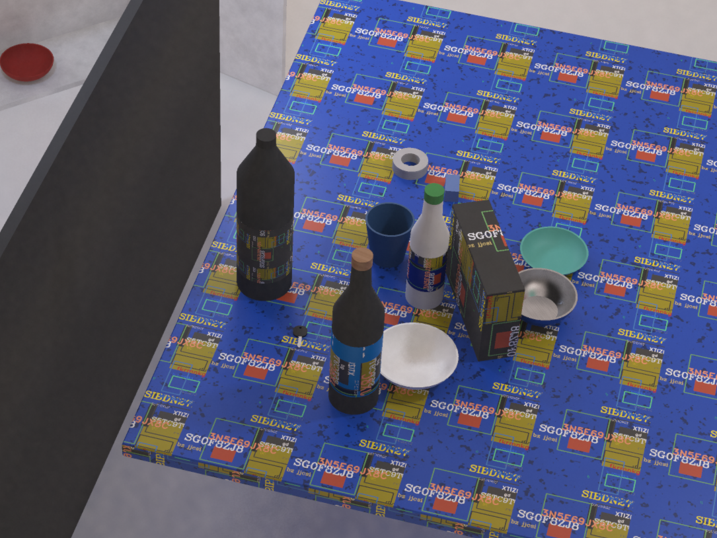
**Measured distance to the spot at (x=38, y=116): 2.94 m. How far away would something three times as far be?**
8.82 m.

